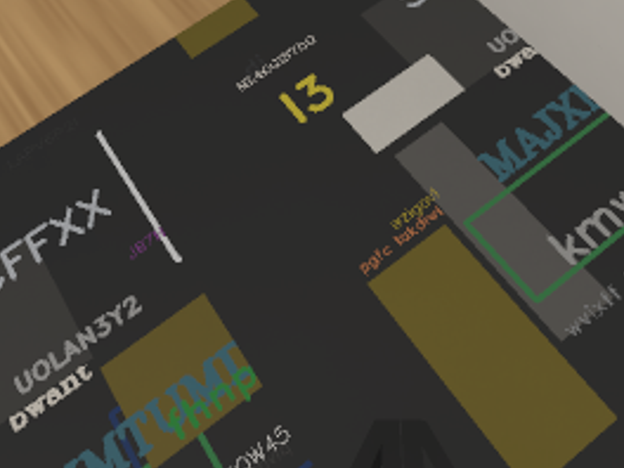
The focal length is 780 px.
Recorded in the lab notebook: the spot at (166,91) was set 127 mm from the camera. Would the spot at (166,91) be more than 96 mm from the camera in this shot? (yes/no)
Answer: Yes
